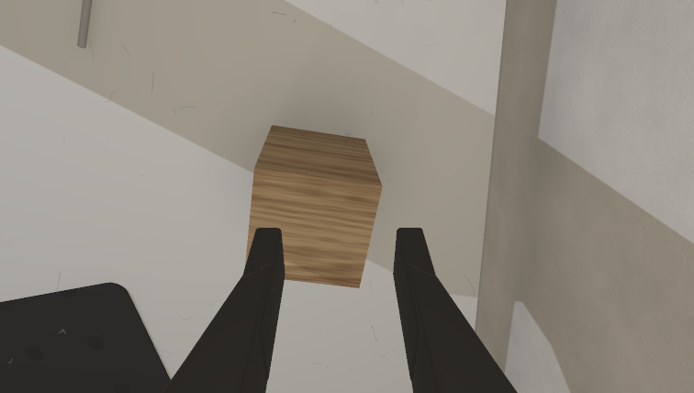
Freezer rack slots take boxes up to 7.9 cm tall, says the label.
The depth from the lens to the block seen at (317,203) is 15.1 cm.
